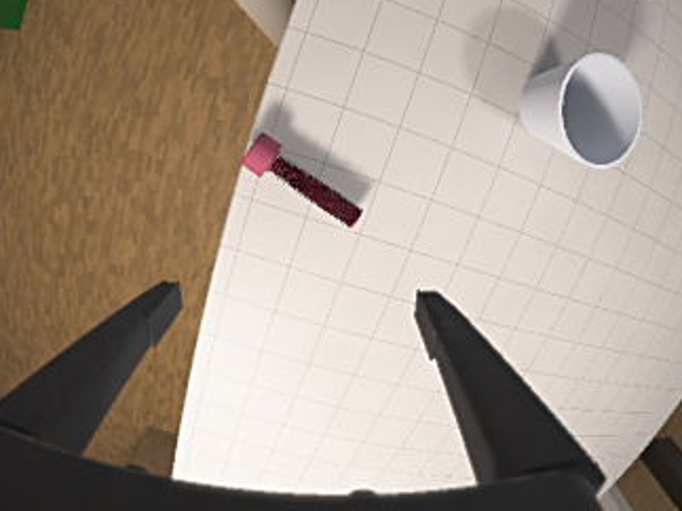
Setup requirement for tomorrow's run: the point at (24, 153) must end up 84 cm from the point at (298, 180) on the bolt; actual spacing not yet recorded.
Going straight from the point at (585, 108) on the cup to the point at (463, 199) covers 14.1 cm.
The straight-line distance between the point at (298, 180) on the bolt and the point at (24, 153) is 141.9 cm.
